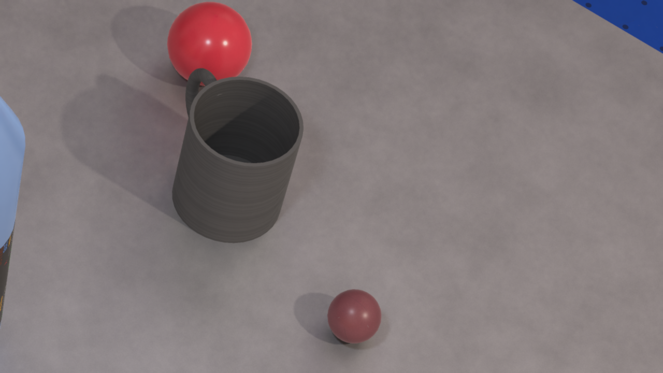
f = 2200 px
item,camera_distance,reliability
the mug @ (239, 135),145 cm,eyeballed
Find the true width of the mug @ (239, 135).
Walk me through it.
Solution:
Distance ≈ 162.1 cm
Edge pixels: (181, 148), (292, 170)
Size in the image = sqrt((292 - 181)^2 + (170 - 148)^2) = 113 px
True size = distance * size in the image / focal length = 162.1 * 113 / 2200 = 8.3 cm
